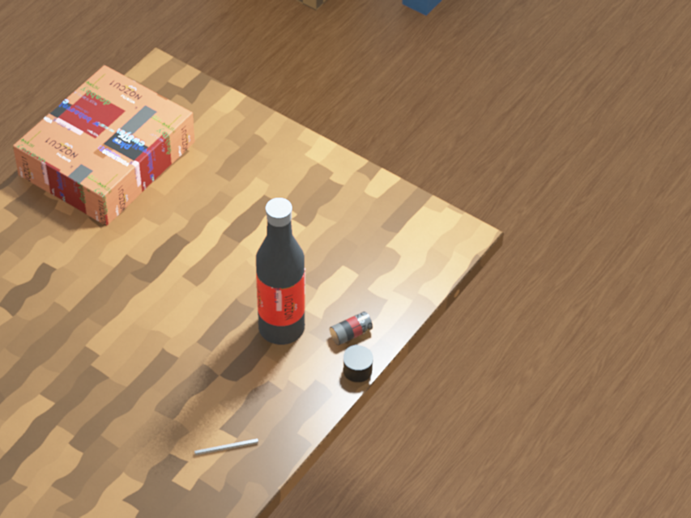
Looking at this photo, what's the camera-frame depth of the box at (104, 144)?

about 2.39 meters

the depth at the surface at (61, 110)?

about 2.43 meters

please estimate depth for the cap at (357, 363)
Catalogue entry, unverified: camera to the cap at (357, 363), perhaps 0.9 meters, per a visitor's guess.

about 2.2 meters

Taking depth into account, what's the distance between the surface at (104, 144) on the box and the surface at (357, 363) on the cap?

about 0.48 meters

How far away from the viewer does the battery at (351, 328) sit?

about 2.24 meters

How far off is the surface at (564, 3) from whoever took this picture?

about 3.97 meters

